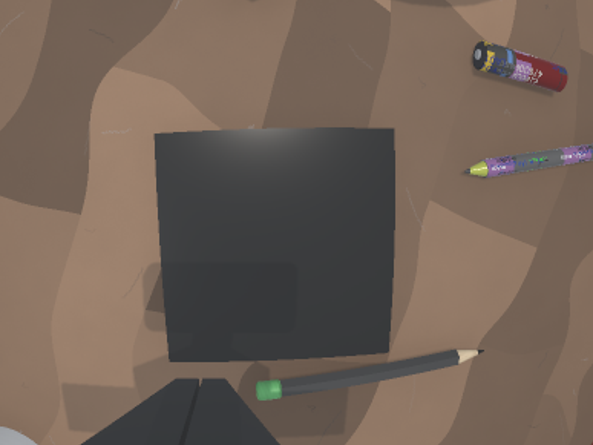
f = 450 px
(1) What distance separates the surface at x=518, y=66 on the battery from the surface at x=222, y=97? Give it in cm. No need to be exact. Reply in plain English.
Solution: Roughly 14 cm.
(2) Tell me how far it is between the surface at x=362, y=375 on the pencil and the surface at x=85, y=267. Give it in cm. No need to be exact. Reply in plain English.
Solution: Just about 14 cm.
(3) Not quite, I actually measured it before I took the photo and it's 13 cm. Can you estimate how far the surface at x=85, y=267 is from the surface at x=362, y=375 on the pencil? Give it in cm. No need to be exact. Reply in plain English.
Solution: From what you told me, 13 cm.
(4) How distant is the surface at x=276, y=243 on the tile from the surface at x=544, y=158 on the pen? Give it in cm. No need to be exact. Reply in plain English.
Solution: I get 13 cm.
